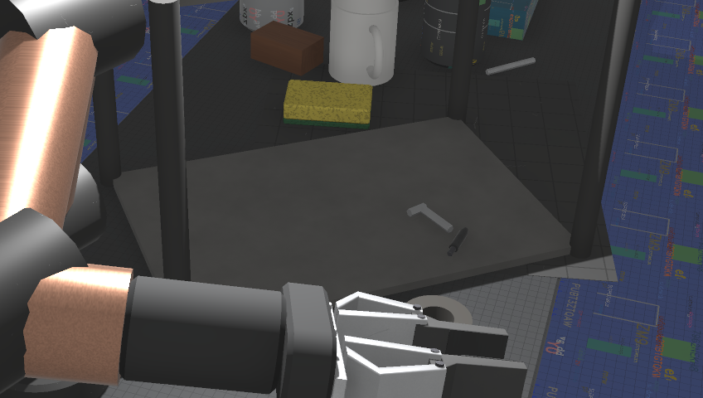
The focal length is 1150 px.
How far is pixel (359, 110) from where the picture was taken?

1283 mm.

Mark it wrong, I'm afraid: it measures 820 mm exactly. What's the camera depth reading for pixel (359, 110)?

820 mm.

